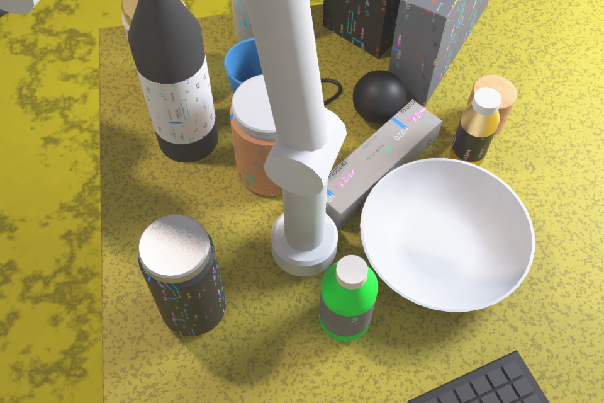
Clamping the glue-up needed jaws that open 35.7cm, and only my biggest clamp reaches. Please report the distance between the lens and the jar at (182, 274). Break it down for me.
Actual size ≈ 6.7 cm
Endpoints: (147, 284), (217, 266)
Size in pixels = √((217 - 147)² + (284 - 266)²) = 72 px
Focal length ≈ 710 px
Distance = focal length × actual size / size in pixels = 710 × 6.7 / 72 = 66.1 cm
